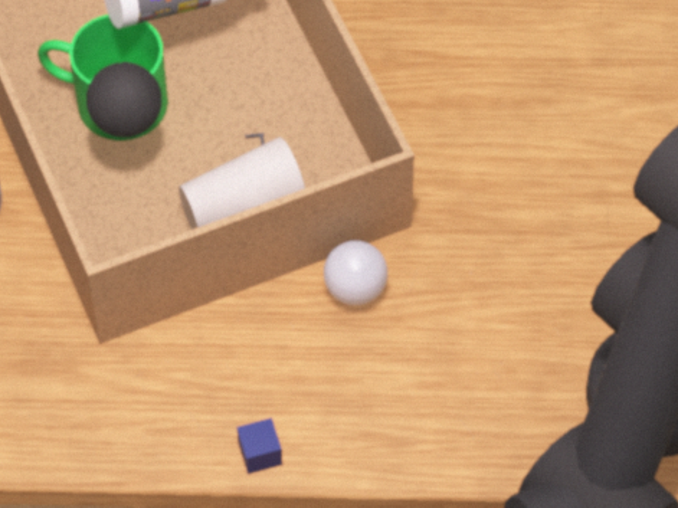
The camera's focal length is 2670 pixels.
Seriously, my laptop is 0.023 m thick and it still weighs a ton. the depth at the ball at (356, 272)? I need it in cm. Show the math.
Actual size ≈ 5.5 cm
Edges: (324, 272), (387, 272)
Size in pixels = 387 - 324 = 63 px
Depth = focal length * actual size / size in pixels = 2670 * 5.5 / 63 = 233.1 cm
